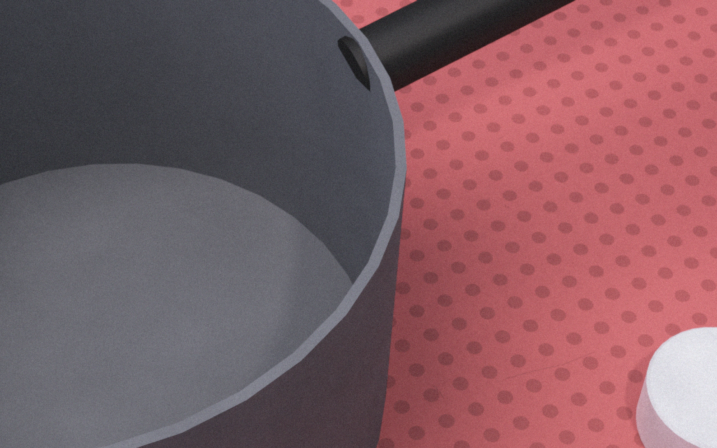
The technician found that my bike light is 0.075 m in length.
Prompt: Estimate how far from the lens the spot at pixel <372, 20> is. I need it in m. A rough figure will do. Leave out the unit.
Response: 0.6

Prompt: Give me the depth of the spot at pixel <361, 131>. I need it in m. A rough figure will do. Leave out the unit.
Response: 0.45

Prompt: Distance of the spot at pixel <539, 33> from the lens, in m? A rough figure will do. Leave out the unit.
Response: 0.6

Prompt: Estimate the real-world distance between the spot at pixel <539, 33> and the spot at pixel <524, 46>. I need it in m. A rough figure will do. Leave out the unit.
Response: 0.01

